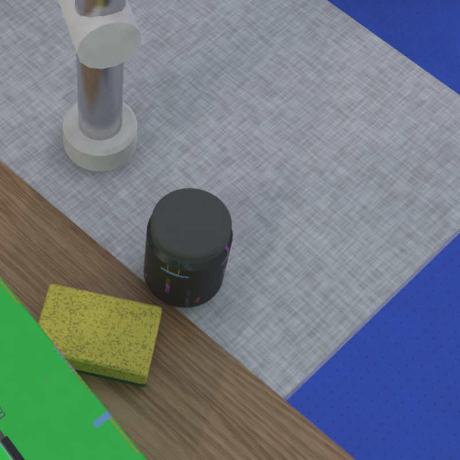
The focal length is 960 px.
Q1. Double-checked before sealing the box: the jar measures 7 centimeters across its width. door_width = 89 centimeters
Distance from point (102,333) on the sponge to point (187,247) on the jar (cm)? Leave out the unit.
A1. 11

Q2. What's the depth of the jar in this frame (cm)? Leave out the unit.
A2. 78

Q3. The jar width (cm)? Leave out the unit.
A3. 7

